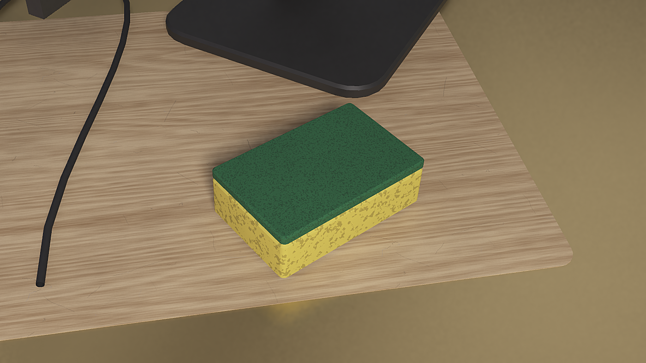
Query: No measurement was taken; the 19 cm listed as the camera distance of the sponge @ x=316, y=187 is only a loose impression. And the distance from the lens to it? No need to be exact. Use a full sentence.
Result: The camera is separated from the sponge @ x=316, y=187 by 44 cm.
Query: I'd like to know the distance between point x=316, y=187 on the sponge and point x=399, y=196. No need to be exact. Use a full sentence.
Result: The direct distance between point x=316, y=187 on the sponge and point x=399, y=196 works out to 5 cm.
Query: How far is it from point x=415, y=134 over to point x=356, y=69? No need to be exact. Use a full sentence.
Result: The segment joining point x=415, y=134 and point x=356, y=69 has a length of 7 cm.
